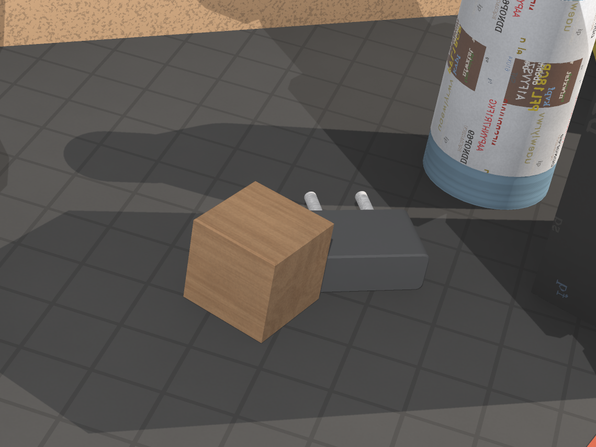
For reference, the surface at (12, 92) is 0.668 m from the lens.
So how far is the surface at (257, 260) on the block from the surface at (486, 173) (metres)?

0.158

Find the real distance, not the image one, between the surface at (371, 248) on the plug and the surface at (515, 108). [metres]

0.101

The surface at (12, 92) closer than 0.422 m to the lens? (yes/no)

no

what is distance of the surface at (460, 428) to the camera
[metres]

0.522

